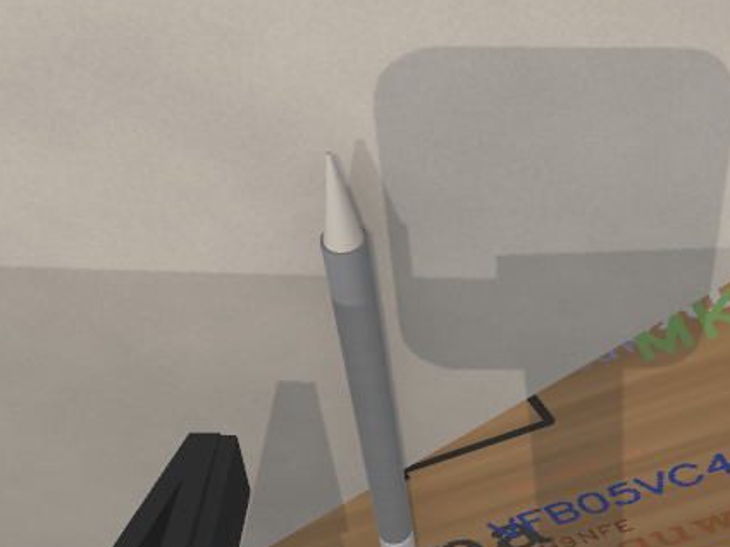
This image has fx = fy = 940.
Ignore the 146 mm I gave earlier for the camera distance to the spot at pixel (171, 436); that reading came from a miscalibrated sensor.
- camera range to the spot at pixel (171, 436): 191 mm.
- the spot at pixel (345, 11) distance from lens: 123 mm.
